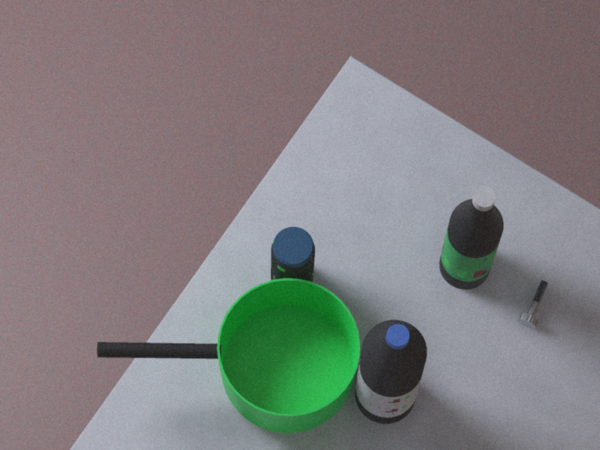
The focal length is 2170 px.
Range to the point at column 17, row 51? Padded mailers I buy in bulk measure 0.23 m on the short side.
I'd say 4.11 m.
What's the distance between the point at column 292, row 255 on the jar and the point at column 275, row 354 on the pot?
Somewhere around 0.18 m.
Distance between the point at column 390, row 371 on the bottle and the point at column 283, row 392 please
Approximately 0.29 m.
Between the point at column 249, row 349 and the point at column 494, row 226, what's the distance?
That's roughly 0.42 m.
